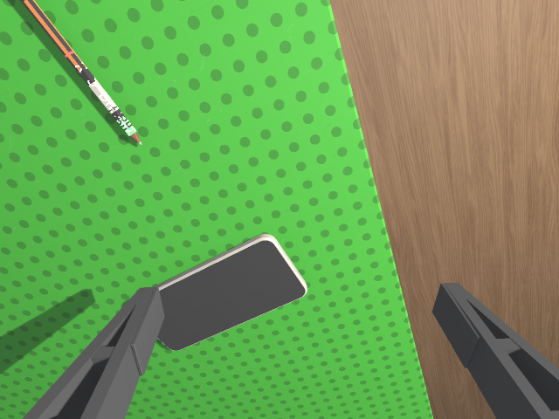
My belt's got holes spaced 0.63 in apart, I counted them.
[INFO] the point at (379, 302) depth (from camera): 13 in
